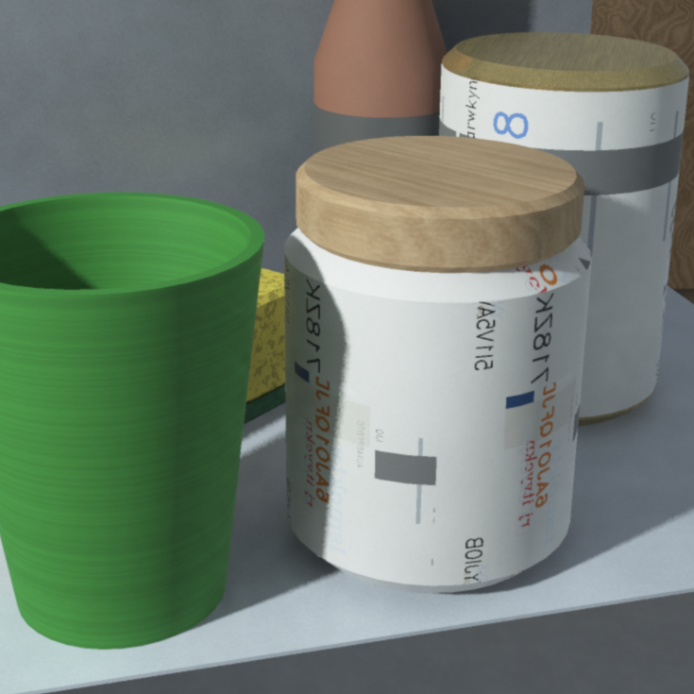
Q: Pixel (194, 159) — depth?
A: roughly 47.1 cm
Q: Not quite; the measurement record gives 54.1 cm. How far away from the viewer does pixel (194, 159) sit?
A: 54.1 cm
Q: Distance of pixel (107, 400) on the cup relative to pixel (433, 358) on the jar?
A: roughly 8.2 cm
